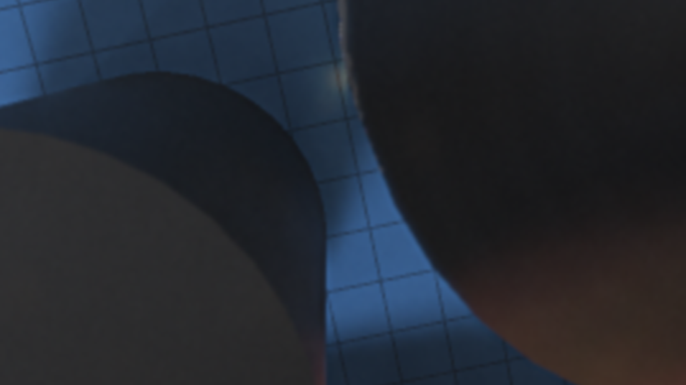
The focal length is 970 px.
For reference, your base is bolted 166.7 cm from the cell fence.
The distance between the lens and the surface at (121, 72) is 15.1 cm.
